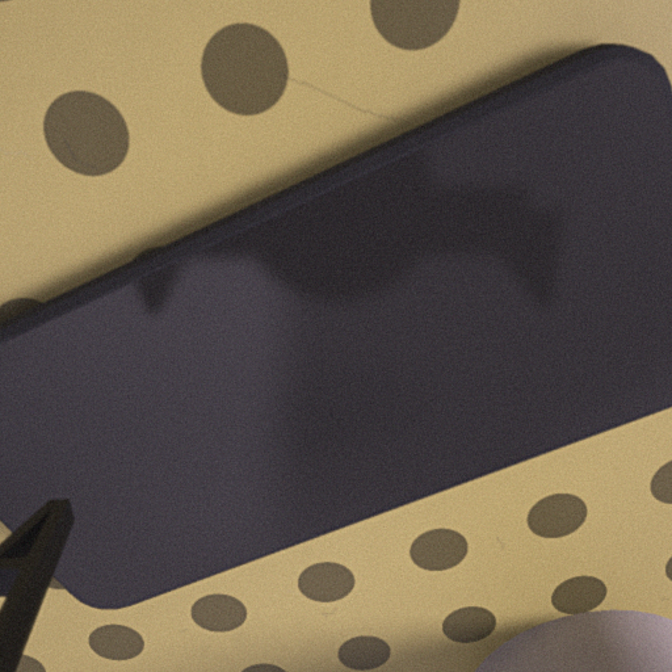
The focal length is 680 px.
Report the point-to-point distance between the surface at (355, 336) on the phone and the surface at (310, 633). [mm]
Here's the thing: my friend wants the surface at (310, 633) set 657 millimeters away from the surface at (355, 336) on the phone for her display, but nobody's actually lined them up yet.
95 millimeters

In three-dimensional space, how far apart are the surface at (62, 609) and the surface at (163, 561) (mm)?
40 millimeters

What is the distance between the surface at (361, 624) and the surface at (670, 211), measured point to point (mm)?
126 millimeters

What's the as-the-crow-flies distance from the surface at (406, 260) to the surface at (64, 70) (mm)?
66 millimeters

